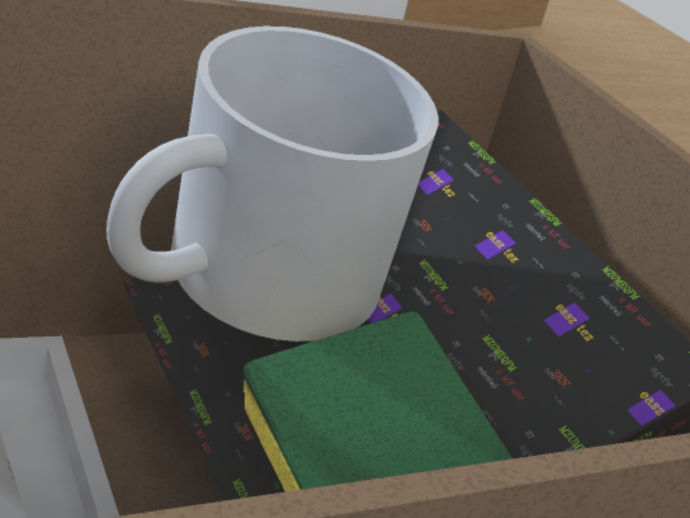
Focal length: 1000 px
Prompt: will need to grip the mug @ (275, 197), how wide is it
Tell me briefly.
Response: Approximately 0.083 metres.

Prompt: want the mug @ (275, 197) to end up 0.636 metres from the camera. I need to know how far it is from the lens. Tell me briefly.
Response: Around 0.312 metres.

